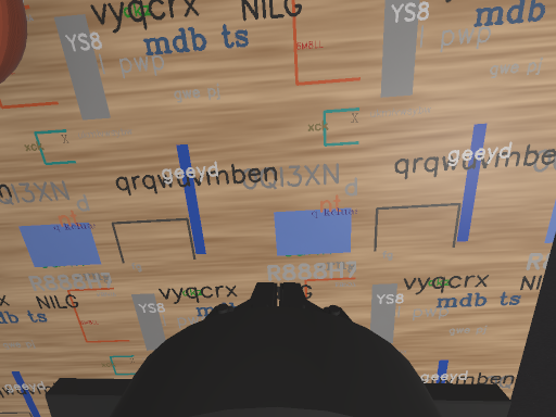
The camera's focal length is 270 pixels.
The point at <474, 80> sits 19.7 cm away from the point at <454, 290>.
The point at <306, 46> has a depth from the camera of 21.4 cm.
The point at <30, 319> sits 30.7 cm from the camera.
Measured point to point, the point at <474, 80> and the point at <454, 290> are 19.7 cm apart.
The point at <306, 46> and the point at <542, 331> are 210.6 cm apart.
